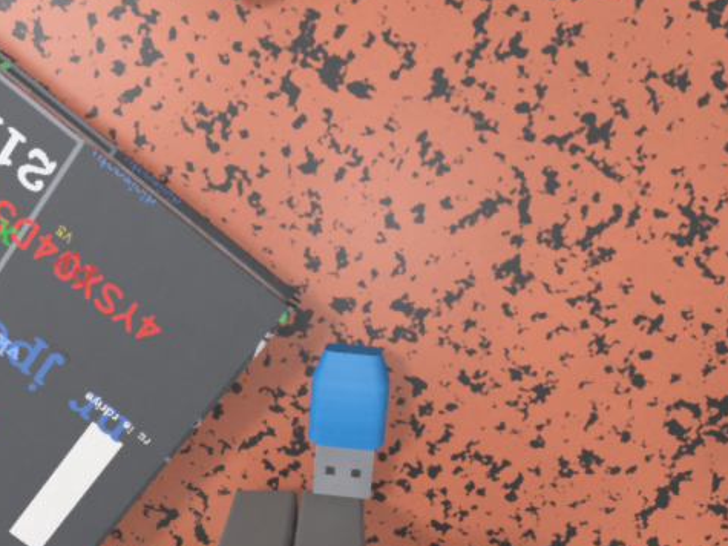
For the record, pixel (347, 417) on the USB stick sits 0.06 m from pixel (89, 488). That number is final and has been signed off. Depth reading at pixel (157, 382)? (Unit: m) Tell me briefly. Depth: 0.101 m.
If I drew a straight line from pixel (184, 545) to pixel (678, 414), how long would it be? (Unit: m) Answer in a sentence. I get 0.124 m.
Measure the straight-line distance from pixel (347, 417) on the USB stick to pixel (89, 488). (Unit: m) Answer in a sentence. It comes to 0.06 m.
